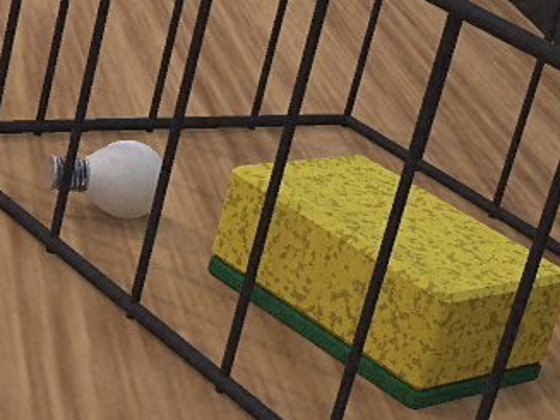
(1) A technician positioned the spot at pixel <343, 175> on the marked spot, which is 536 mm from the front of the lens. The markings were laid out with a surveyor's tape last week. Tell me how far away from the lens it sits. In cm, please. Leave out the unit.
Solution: 53.6
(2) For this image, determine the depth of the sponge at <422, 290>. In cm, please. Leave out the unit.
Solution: 47.5
